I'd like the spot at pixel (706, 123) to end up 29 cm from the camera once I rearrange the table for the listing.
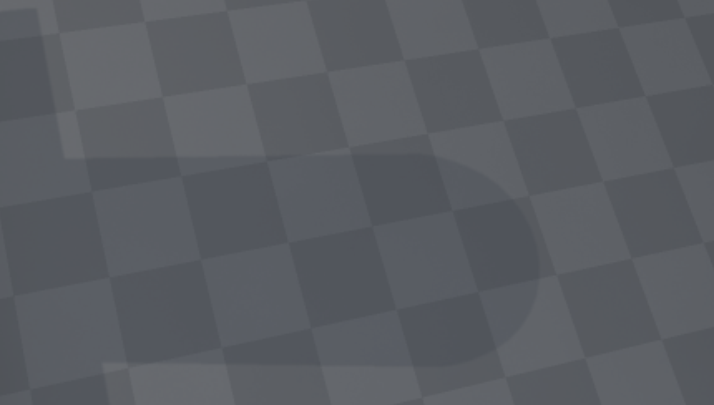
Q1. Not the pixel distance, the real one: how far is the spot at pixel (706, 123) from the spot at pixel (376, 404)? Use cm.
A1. 12 cm

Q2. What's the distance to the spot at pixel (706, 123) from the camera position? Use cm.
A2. 25.2 cm

